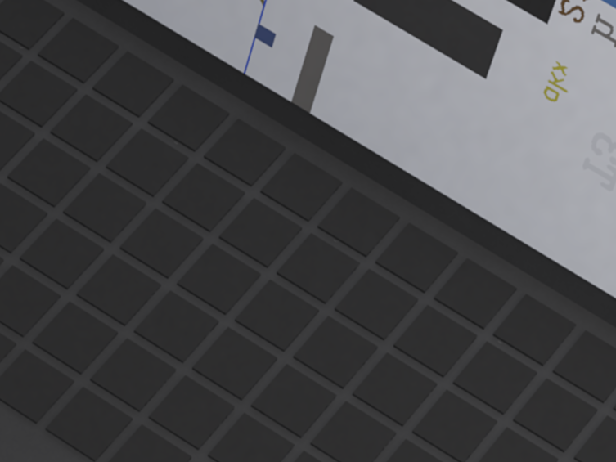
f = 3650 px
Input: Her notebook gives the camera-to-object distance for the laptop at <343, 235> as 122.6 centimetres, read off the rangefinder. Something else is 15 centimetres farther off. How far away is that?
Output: 137.6 centimetres
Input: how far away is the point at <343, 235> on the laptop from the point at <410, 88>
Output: about 5.5 centimetres
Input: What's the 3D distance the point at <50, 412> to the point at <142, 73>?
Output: about 14 centimetres
